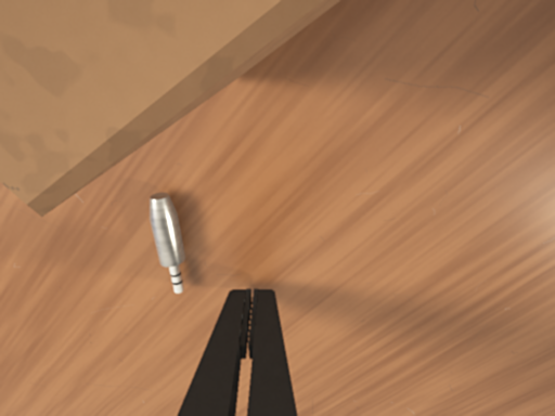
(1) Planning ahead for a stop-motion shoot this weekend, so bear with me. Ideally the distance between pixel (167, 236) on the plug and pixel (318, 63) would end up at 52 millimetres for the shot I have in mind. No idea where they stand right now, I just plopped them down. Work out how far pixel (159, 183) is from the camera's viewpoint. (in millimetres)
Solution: 97
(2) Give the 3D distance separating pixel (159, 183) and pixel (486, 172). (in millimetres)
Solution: 101
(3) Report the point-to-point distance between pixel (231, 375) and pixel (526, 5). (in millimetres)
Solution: 118
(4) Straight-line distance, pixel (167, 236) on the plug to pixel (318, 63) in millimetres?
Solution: 67
